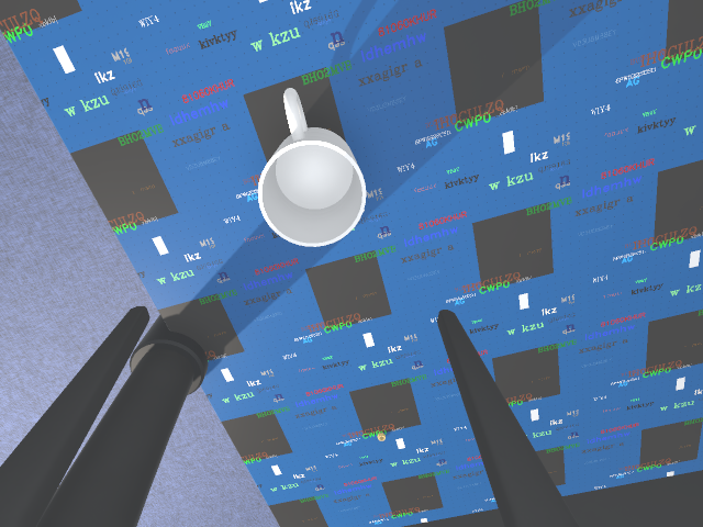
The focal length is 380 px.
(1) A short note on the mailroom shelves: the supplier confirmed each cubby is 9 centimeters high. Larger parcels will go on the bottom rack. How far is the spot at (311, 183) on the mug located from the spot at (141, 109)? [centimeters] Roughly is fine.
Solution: 17 centimeters
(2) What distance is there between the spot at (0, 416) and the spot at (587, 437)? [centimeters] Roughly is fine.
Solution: 182 centimeters
